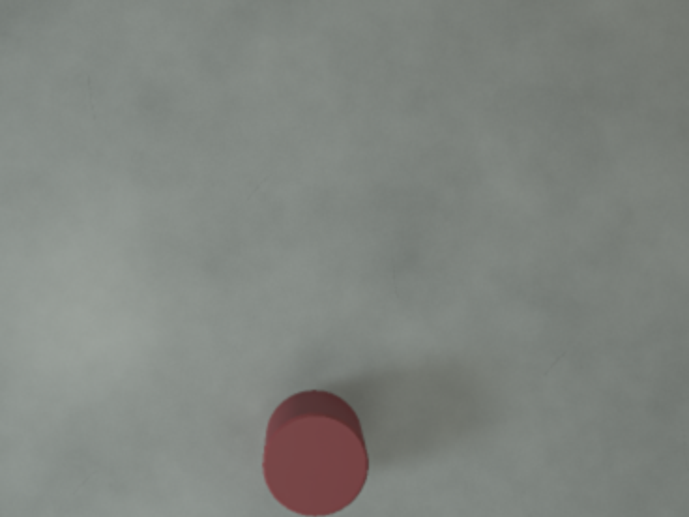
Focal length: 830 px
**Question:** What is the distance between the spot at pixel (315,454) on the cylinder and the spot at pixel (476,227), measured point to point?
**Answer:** approx. 12.1cm

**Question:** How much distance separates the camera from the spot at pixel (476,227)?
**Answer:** approx. 37.3cm

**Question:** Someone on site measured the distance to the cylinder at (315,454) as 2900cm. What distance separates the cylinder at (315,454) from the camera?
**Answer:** I think there's been a mix-up: it looks like 34.3cm, not 2900cm.

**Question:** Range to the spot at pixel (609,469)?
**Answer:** approx. 38.9cm

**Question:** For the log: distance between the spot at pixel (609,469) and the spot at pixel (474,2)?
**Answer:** approx. 21.9cm

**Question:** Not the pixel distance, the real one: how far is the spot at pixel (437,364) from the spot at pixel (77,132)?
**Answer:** approx. 19cm

